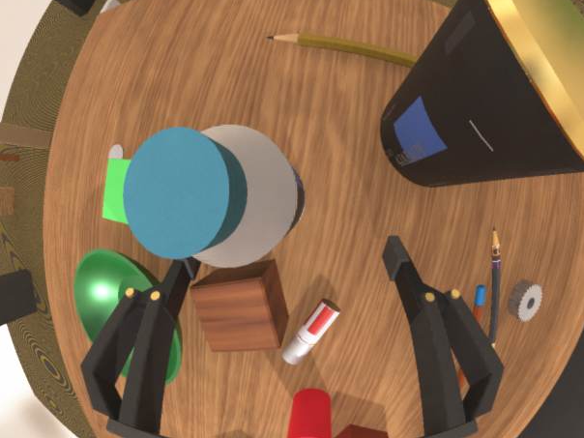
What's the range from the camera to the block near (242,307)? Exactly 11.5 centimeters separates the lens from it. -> 11.5 centimeters.
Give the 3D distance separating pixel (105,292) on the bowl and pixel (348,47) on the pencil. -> 26.8 centimeters.
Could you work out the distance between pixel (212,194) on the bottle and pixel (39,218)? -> 255.2 centimeters.
